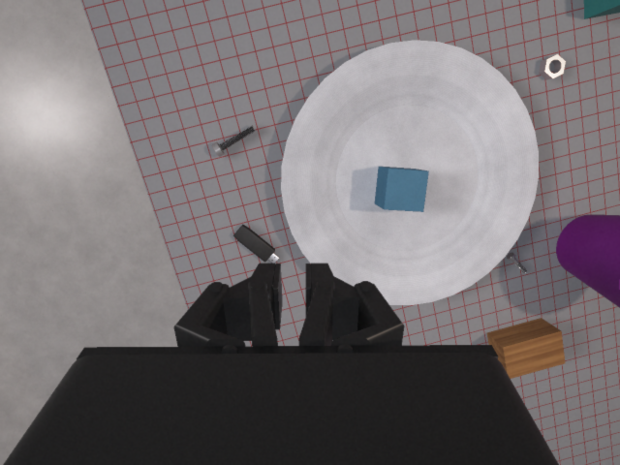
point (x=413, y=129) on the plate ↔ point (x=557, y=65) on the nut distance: 5.1 inches
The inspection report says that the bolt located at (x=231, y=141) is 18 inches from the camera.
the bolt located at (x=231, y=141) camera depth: 18 inches
